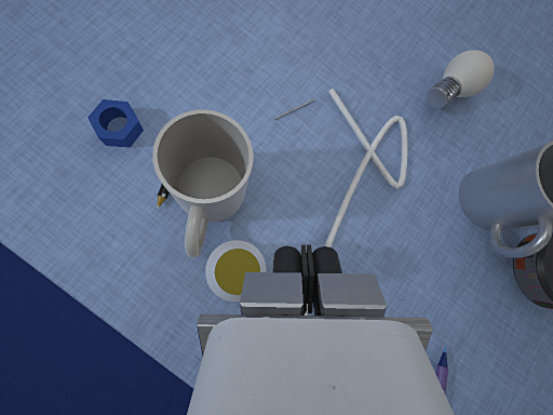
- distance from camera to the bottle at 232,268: 201 millimetres
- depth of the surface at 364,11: 379 millimetres
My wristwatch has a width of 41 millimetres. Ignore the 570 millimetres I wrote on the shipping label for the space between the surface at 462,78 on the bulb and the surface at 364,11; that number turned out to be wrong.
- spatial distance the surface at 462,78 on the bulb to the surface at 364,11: 146 millimetres
